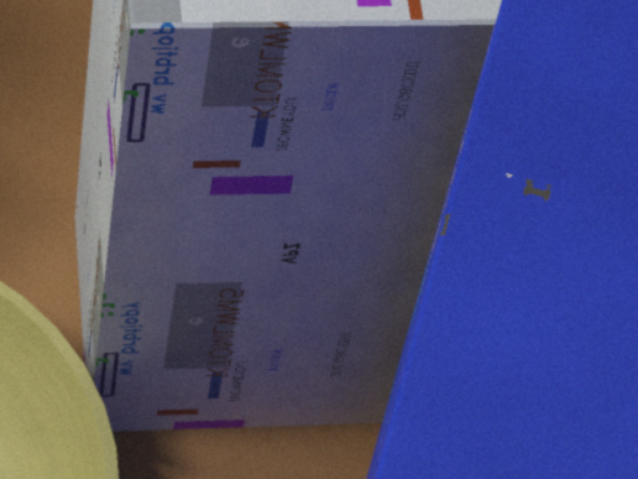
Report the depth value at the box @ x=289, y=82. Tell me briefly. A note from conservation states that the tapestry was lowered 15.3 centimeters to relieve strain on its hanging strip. About 56.2 centimeters from the camera.
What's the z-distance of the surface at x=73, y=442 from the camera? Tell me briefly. Maybe 65.1 centimeters.
